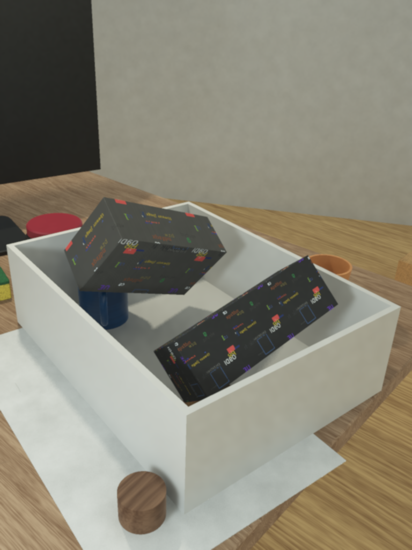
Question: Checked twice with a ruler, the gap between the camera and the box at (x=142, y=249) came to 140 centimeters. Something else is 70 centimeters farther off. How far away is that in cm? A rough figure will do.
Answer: 210 centimeters

